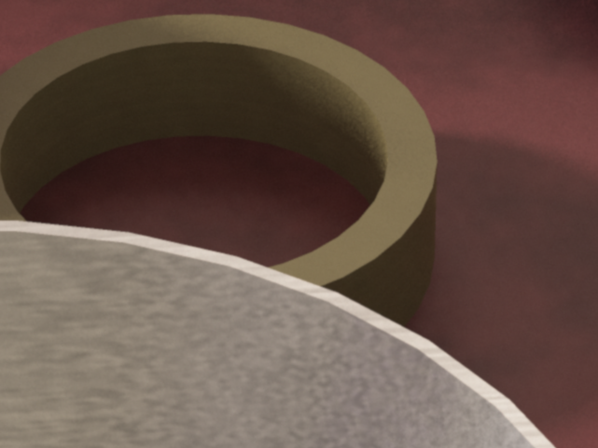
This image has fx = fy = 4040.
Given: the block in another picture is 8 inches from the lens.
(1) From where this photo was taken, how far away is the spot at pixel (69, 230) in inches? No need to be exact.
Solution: 29 inches
